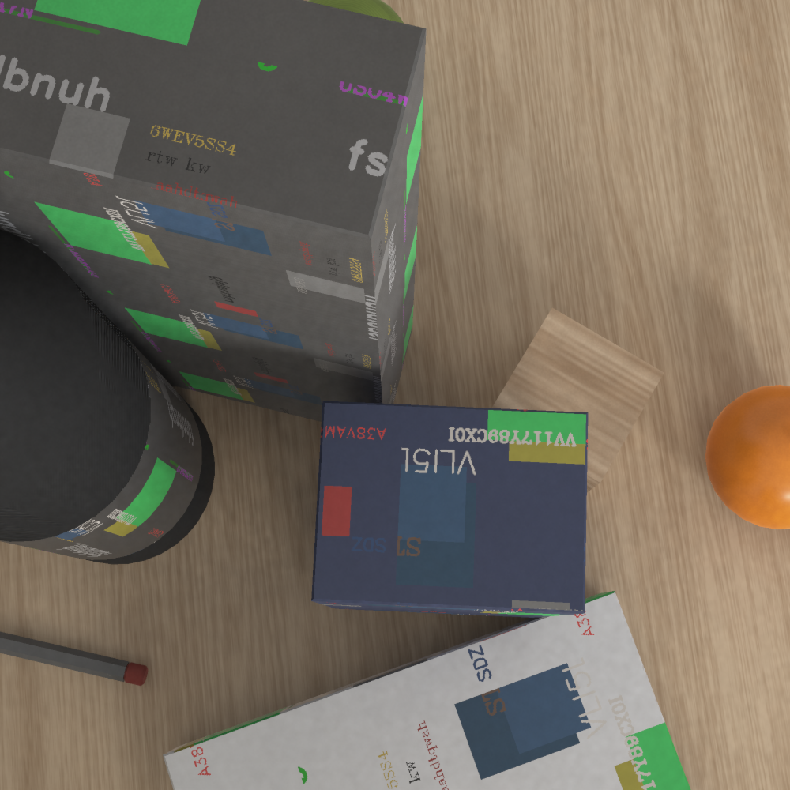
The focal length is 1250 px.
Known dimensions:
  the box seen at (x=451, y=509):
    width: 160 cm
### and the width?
I think there's been a mix-up: it looks like 9 cm, not 160 cm.

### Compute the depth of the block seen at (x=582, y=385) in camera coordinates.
53.7 cm.

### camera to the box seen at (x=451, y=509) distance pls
41.8 cm.

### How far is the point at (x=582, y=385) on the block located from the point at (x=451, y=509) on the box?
14.1 cm.

